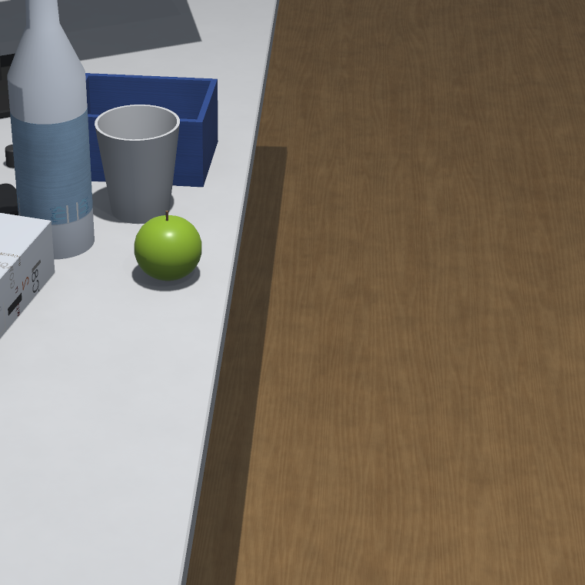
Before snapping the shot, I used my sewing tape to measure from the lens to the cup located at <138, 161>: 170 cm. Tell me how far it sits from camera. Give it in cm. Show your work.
Depth = 170.0 cm, as given
So the depth is 170.0 cm.
